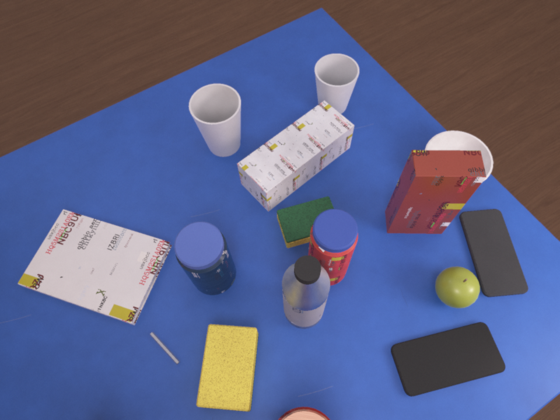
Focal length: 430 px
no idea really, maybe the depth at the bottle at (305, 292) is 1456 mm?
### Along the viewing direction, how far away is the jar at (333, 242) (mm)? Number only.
525

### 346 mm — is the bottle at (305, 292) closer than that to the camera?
no

